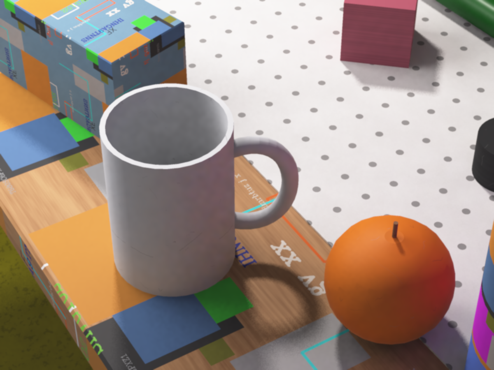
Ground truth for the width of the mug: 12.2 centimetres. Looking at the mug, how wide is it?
12.2 centimetres

